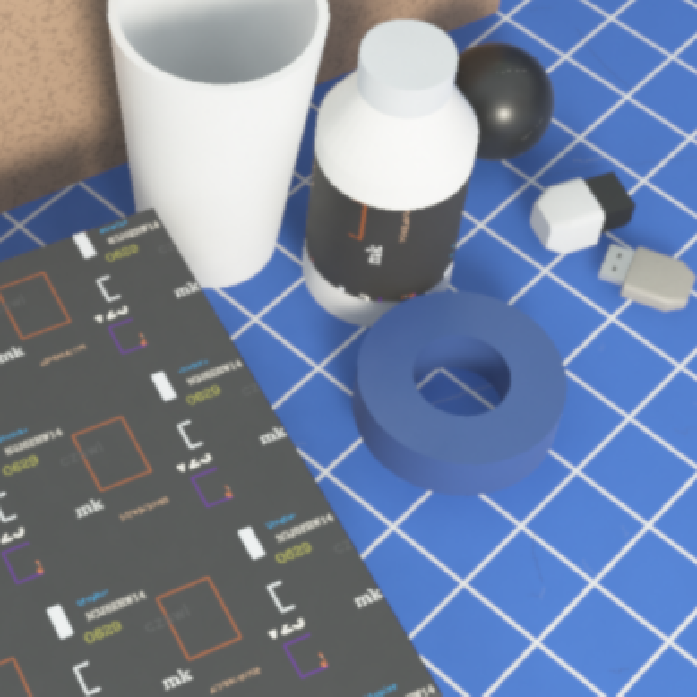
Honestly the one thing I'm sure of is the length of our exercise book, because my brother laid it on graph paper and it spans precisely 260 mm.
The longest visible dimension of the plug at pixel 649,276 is 30 mm.
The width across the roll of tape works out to 67 mm.
